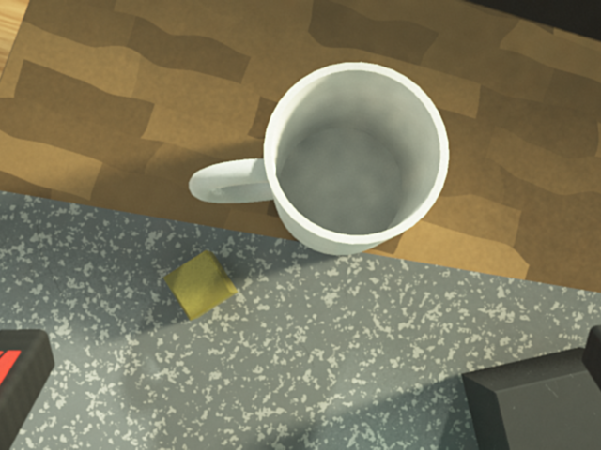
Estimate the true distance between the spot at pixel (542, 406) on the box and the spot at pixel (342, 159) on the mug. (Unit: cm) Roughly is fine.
16 centimetres.
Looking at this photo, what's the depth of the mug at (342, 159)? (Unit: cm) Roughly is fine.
33 centimetres.
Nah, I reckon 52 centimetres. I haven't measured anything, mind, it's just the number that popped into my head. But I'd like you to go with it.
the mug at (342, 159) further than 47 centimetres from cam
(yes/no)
No.
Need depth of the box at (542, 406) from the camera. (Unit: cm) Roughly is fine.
26 centimetres.
